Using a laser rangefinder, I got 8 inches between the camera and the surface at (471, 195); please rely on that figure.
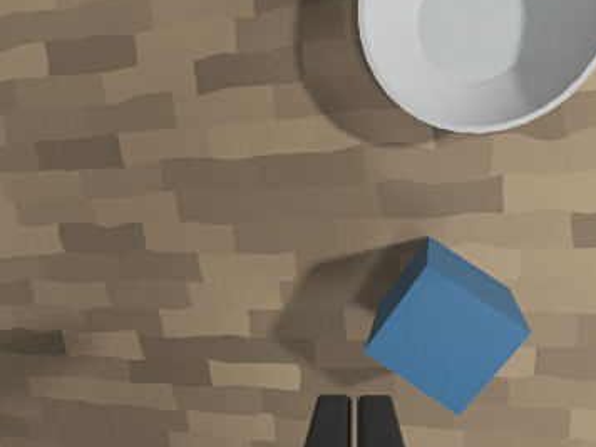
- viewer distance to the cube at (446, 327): 7 inches.
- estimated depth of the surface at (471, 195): 8 inches.
